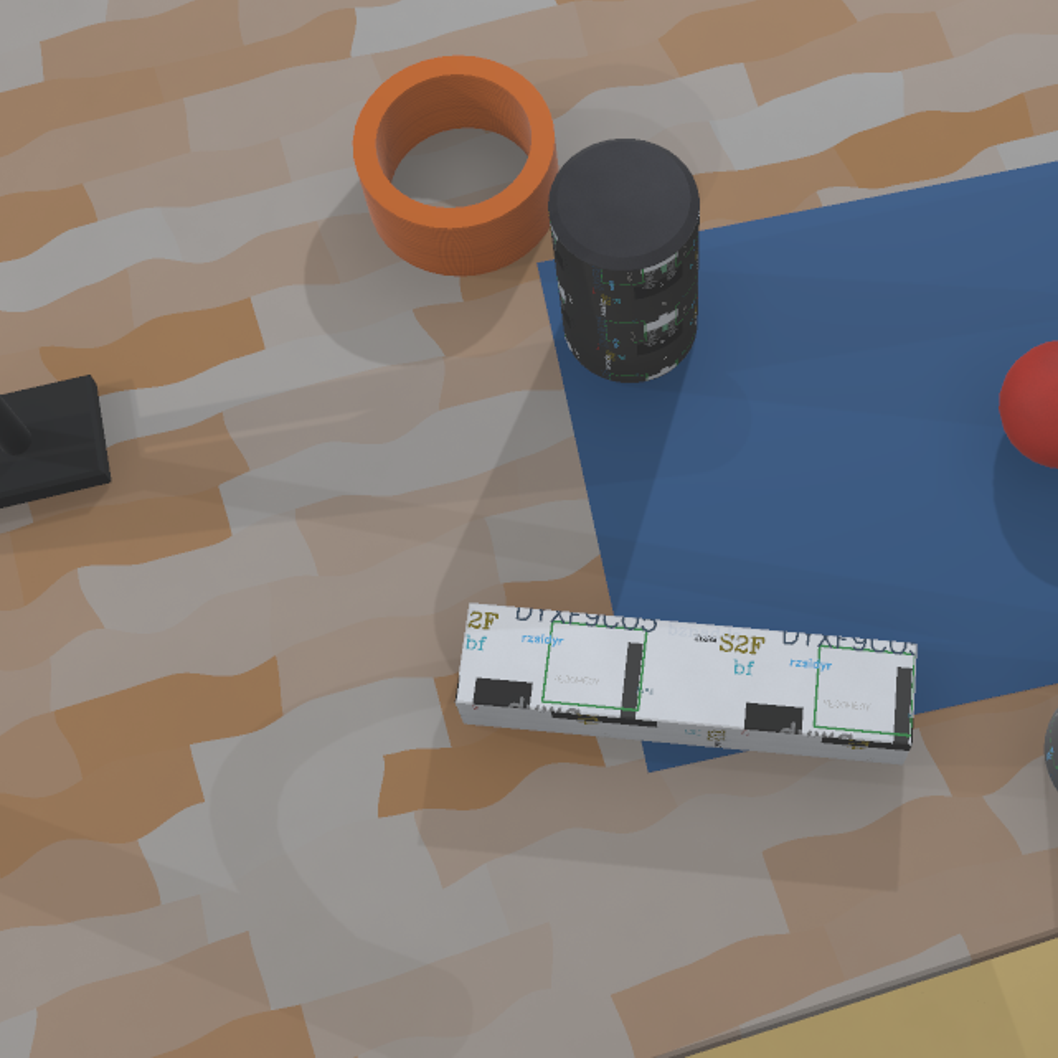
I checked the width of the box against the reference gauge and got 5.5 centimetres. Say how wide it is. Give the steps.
Actual span = 5.5 cm (your figure)
So the width is 5.5 cm.
